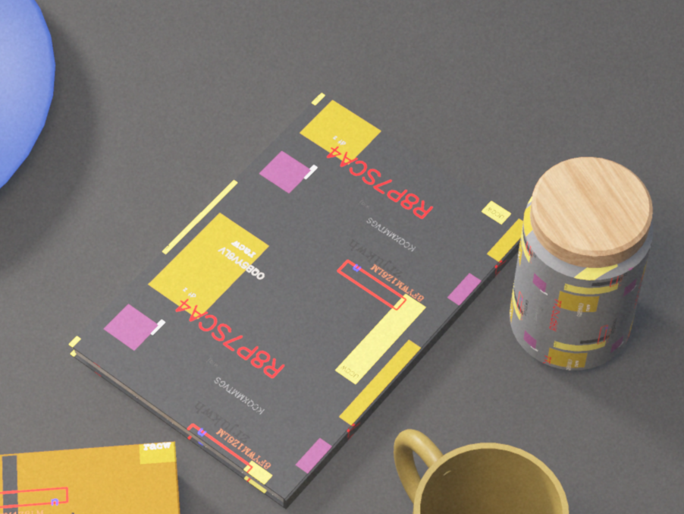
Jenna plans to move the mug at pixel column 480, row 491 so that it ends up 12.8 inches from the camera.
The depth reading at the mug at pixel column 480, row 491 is 46.6 inches.
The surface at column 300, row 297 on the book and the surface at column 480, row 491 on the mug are 6.7 inches apart.
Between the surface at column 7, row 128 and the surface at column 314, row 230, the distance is 7.5 inches.
